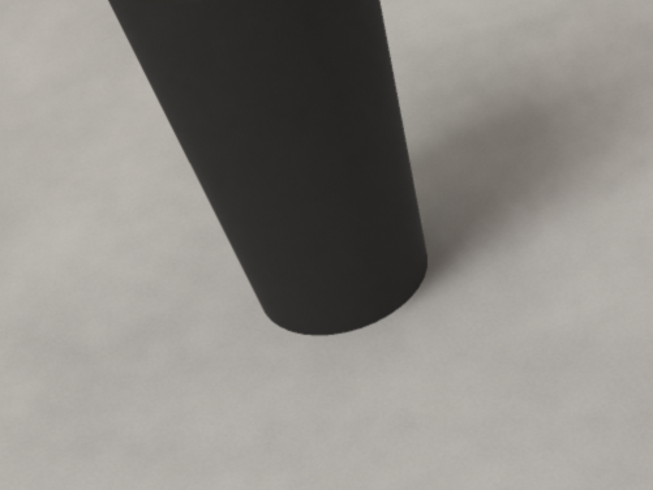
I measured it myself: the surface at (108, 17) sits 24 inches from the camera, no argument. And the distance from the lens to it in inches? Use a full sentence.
The camera sees the surface at (108, 17) at a depth of 24 inches.

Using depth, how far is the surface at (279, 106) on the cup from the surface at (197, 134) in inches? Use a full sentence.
Measured point to point, the surface at (279, 106) on the cup and the surface at (197, 134) are 0.8 inches apart.

